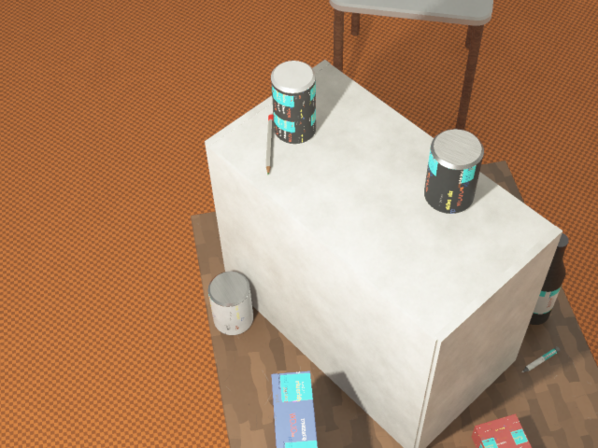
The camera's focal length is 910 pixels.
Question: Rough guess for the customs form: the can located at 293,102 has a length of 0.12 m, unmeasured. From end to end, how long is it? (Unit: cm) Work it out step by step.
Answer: Distance ≈ 138.0 cm
Edge pixels: (293, 61), (293, 144)
Size in pixels = 144 - 61 = 83 px
Physical size = distance · size in pixels / focal length = 138.0 · 83 / 910 = 12.6 cm
